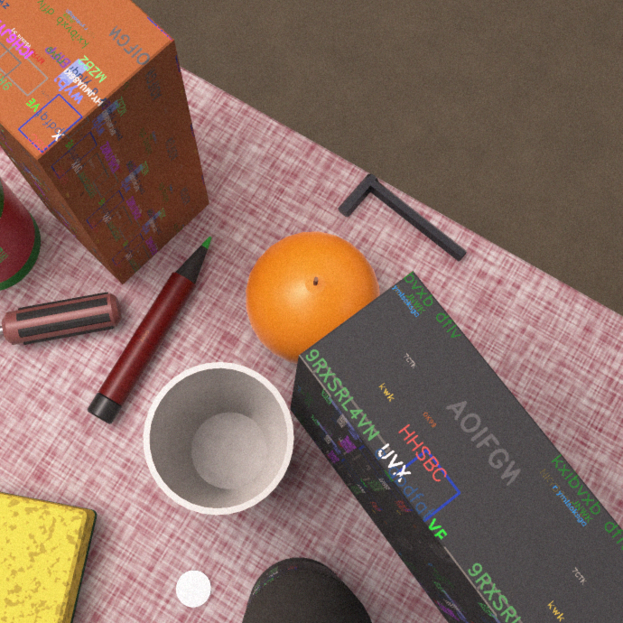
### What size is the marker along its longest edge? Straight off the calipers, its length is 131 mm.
131 mm.

